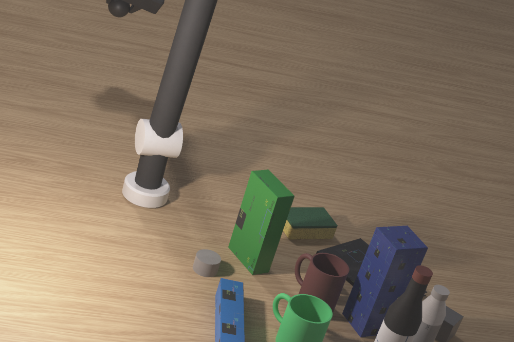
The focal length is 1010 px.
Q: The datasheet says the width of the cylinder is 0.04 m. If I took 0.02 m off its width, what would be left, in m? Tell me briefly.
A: Going by the figure you gave, it's 0.02 m.
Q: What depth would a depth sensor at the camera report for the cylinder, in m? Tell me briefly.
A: The depth is 1.64 m.
